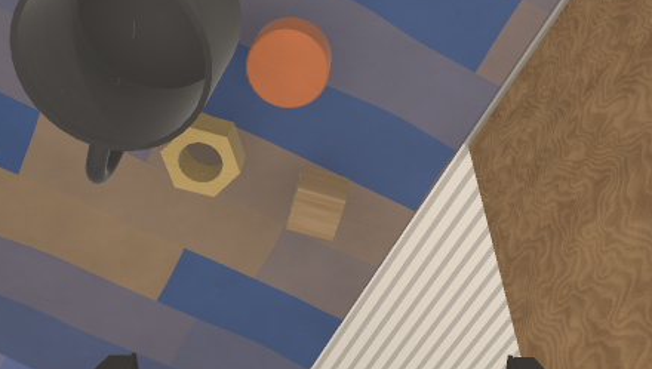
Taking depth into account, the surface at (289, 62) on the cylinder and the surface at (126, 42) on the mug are 0.091 metres apart.
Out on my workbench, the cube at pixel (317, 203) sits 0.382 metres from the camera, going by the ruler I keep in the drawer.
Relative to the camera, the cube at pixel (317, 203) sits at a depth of 0.382 metres.
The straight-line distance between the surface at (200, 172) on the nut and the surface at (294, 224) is 0.058 metres.
